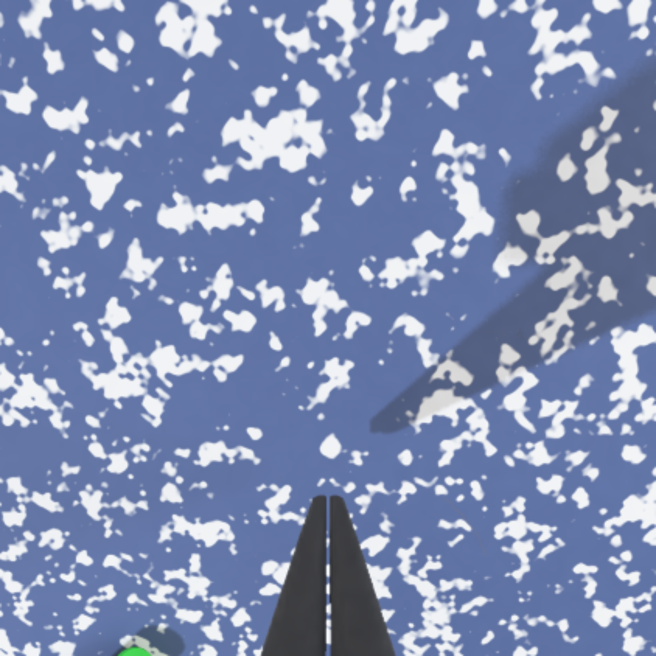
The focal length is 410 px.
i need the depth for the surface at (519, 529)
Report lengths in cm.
13.9 centimetres
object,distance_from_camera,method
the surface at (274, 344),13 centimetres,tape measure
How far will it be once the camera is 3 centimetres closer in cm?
10 centimetres
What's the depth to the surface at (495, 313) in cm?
12.6 centimetres
